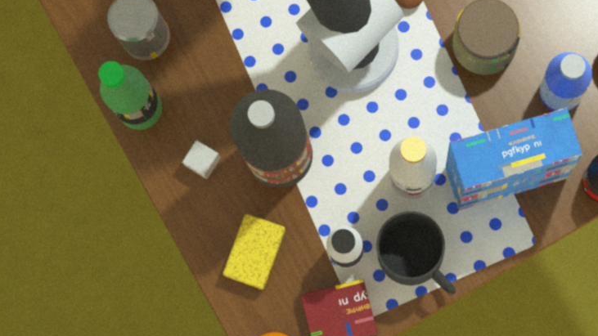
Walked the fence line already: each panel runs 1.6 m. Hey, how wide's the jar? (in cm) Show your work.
Depth ≈ 215.6 cm
Edges: (455, 26), (517, 46)
Size in pixels = √((517 − 455)² + (46 − 26)²) = 65 px
Focal length ≈ 1680 px
Actual size = depth × size in pixels ÷ focal length = 215.6 × 65 ÷ 1680 = 8.3 cm
